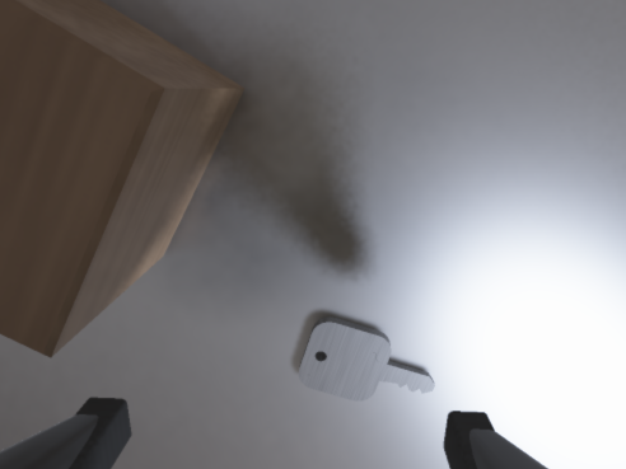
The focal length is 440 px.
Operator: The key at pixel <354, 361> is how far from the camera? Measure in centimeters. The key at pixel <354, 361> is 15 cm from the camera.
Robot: 15
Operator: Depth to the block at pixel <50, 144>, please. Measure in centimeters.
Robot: 7.5
